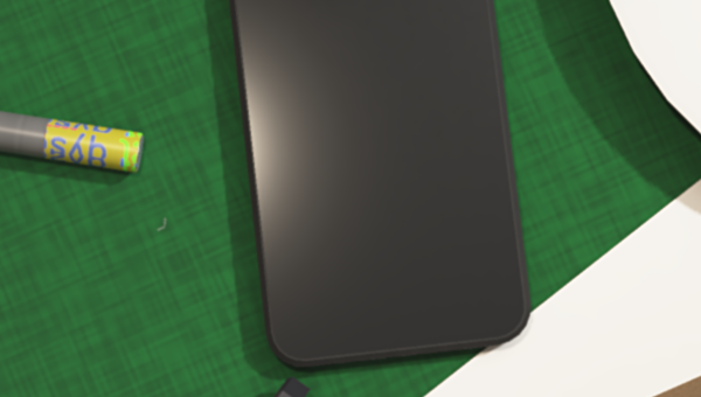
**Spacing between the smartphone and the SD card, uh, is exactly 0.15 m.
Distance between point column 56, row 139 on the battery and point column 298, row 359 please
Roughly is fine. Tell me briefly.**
Roughly 0.09 m in a straight line.

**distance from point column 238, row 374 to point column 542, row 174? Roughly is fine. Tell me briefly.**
Approximately 0.1 m.

